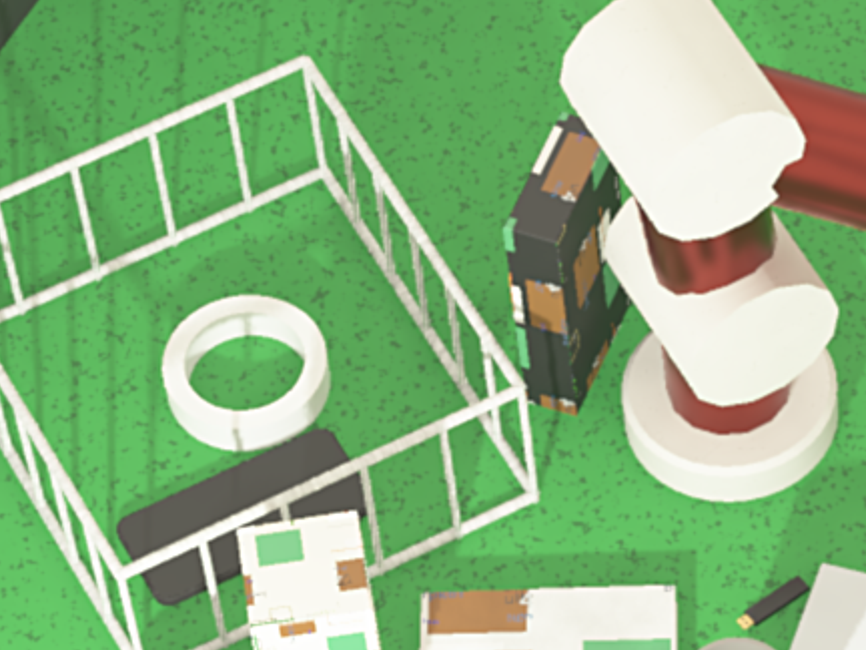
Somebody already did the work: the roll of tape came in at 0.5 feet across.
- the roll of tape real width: 0.5 feet
